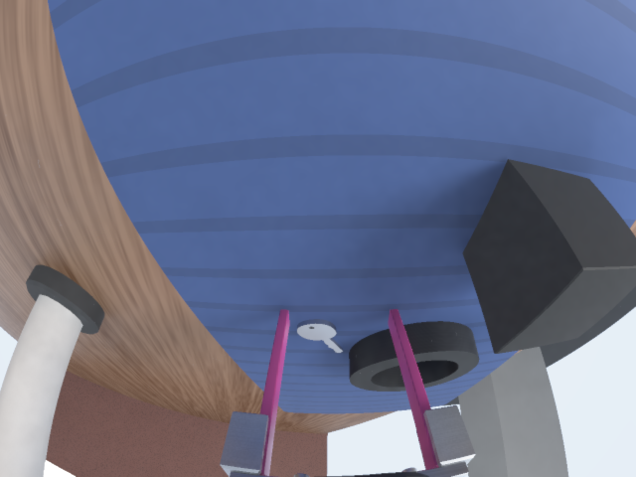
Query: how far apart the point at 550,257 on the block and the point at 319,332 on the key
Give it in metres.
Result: 0.157 metres
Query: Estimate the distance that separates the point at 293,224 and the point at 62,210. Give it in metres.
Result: It's about 0.144 metres.
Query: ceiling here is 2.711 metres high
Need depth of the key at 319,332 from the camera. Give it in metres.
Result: Depth: 0.195 metres.
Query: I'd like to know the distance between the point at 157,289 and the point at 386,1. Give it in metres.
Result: My estimate is 0.201 metres.
